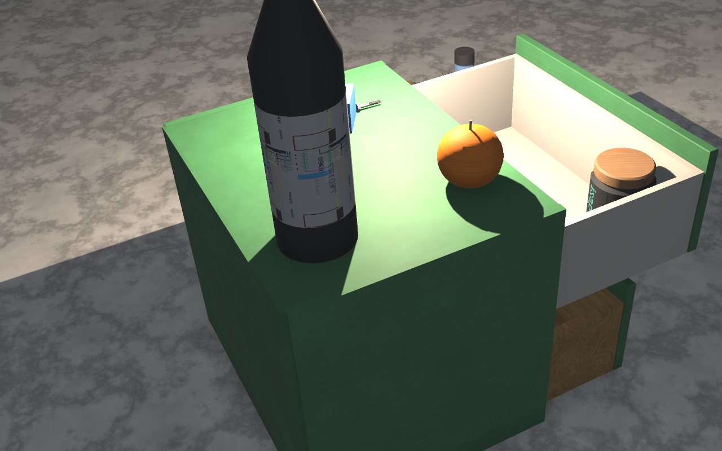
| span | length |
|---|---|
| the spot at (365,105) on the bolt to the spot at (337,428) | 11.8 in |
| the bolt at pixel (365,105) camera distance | 30.7 in. |
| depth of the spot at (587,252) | 27.7 in. |
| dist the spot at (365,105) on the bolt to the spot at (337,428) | 11.8 in. |
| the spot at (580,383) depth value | 31.9 in. |
